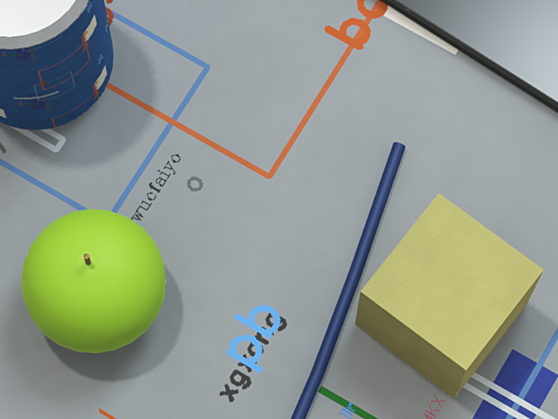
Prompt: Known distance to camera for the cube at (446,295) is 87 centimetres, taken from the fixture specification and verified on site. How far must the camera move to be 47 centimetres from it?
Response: 40 centimetres.

